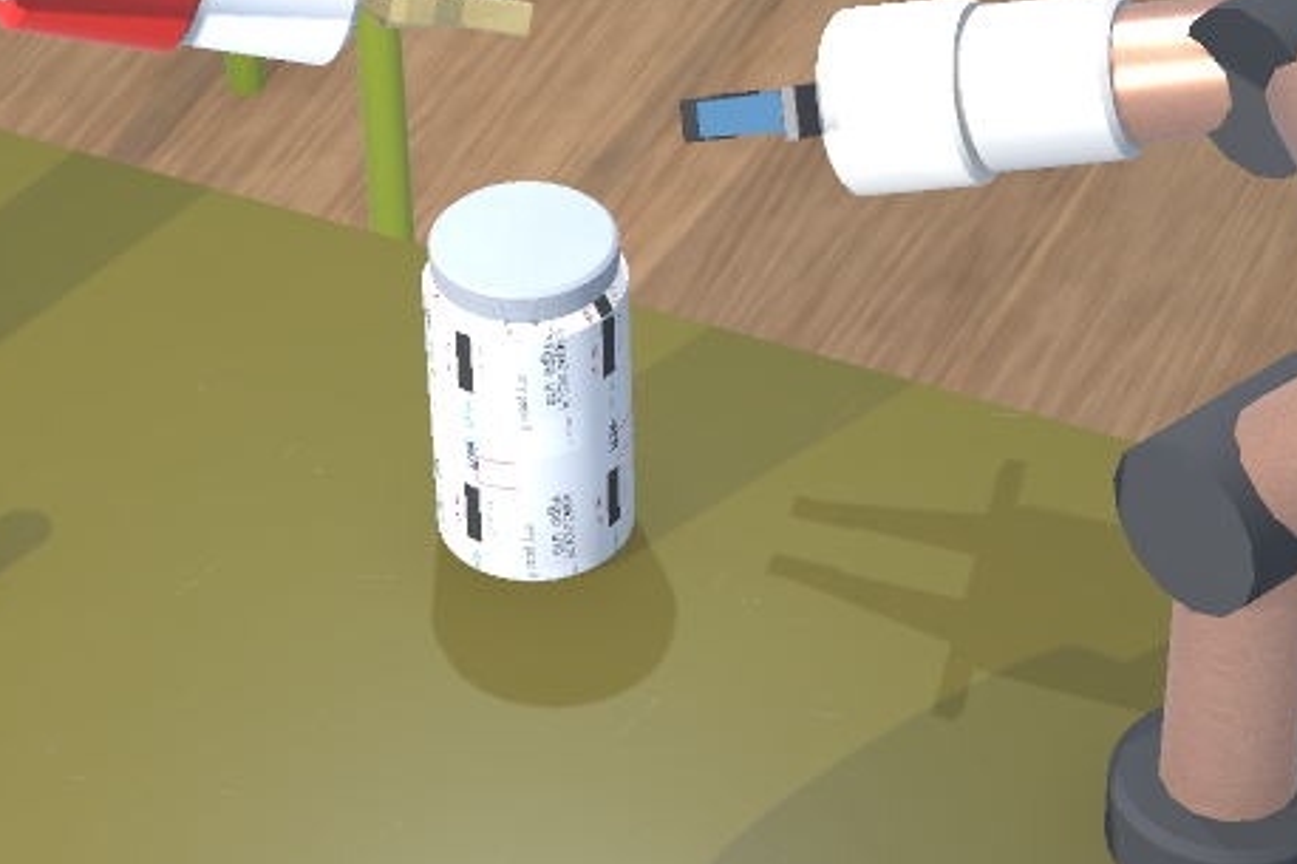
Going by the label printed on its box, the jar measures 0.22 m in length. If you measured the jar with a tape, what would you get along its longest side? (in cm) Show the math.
True span = 22.0 cm (given)
No estimate is needed, so the answer is 22.0 cm.
